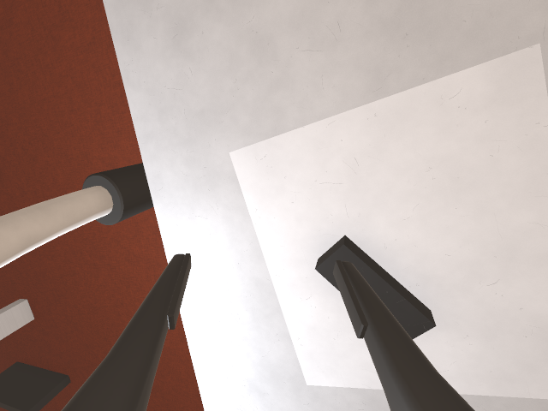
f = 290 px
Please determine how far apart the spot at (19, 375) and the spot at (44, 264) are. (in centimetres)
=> 99.6 cm
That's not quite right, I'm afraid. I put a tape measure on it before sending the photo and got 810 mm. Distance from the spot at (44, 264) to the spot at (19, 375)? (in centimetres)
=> 81 cm
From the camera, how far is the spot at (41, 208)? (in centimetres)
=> 26.8 cm
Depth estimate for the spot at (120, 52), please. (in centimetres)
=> 31.3 cm
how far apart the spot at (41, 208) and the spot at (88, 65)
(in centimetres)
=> 85.7 cm
